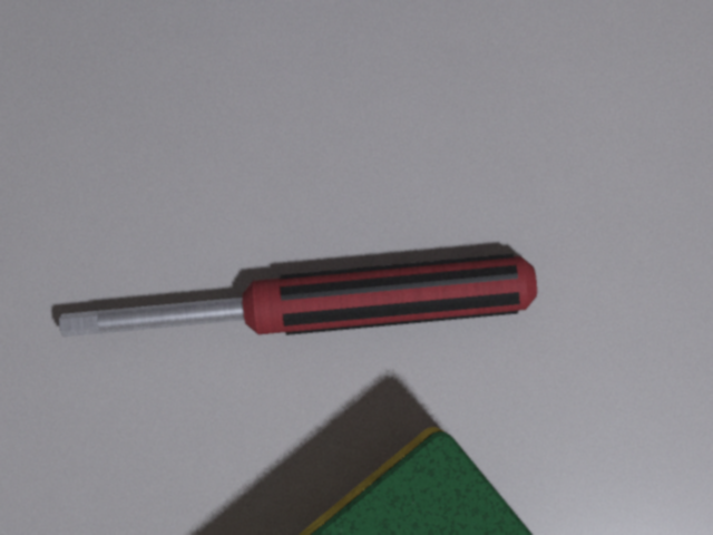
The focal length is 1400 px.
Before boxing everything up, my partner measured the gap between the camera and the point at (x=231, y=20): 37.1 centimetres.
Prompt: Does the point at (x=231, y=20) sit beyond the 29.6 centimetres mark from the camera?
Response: Yep.

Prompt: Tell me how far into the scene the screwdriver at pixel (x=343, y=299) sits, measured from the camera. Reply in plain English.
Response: The depth is 35 centimetres.

